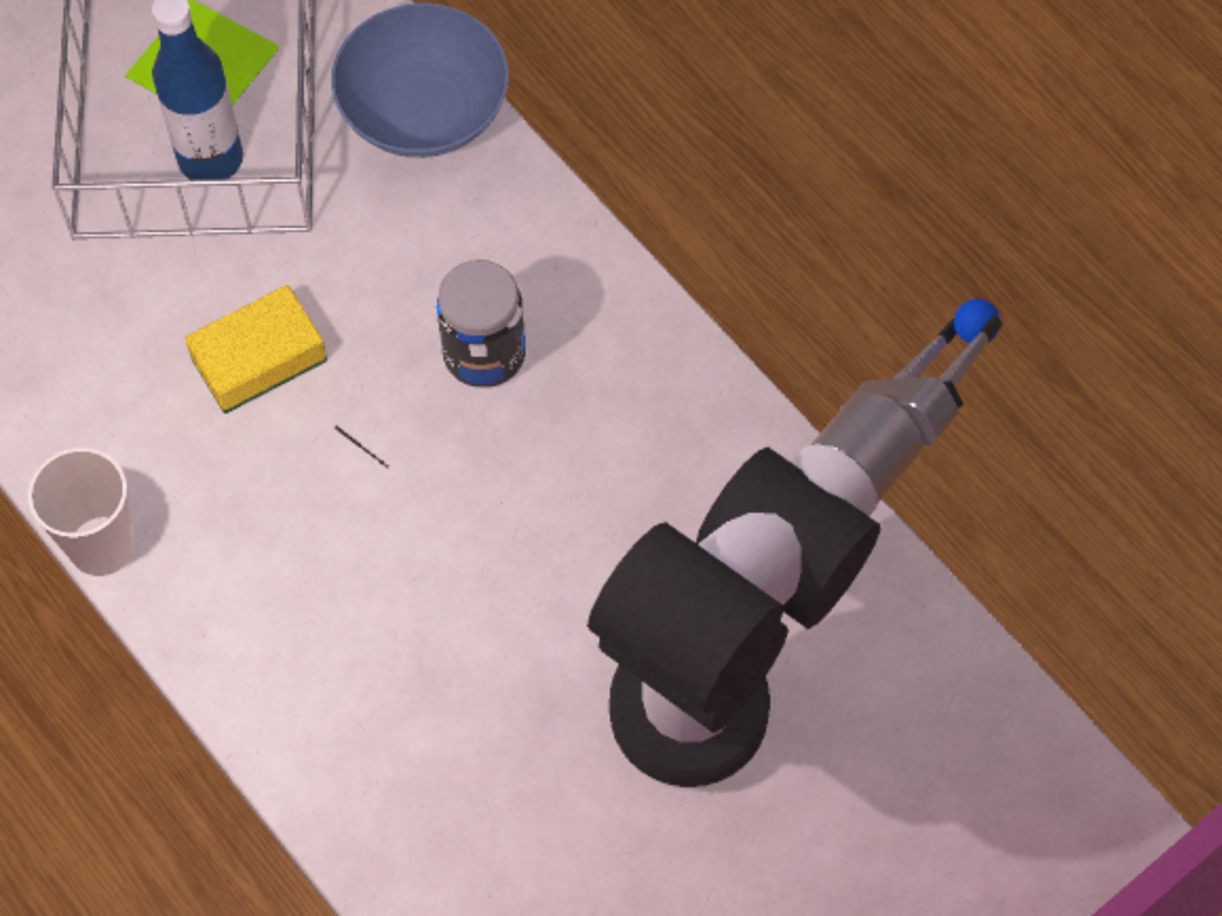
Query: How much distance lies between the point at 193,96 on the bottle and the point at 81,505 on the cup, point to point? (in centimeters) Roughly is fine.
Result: The segment joining the point at 193,96 on the bottle and the point at 81,505 on the cup has a length of 36 centimetres.
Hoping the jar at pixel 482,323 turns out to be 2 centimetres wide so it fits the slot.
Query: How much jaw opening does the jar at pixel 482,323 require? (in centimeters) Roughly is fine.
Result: The jar at pixel 482,323 has a width of 7 centimetres.
